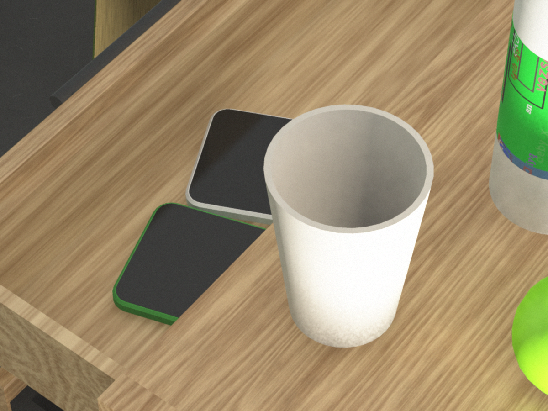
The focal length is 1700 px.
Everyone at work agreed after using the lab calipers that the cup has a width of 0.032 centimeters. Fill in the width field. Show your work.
0.032 centimeters can't be right, so I'll go by the picture.
Distance from the camera ~ 72.7 cm
Opposite edges: (269, 204), (414, 244)
Size in the image = sqrt((414 - 269)**2 + (244 - 204)**2) = 150 px
Real size = distance from the camera * size in the image / focal length = 72.7 * 150 / 1700 = 6.4 cm
